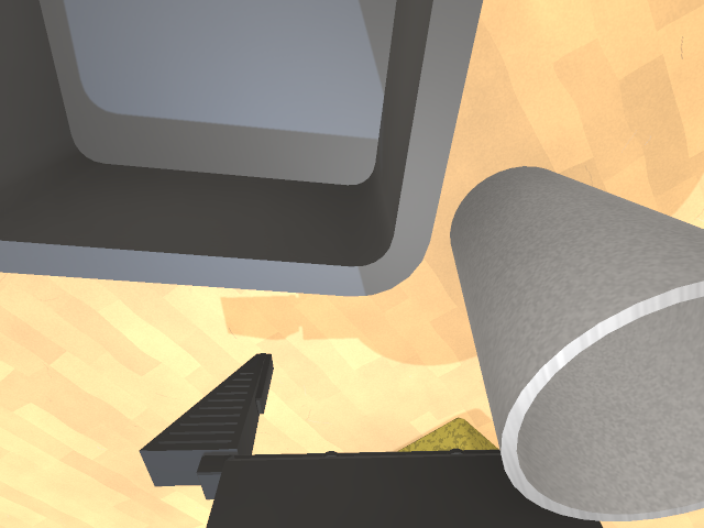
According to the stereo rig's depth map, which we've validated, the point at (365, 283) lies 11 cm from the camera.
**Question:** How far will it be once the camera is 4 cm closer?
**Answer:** 7 cm

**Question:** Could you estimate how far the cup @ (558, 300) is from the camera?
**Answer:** around 8.7 cm

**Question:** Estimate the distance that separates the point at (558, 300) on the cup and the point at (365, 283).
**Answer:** around 4.7 cm

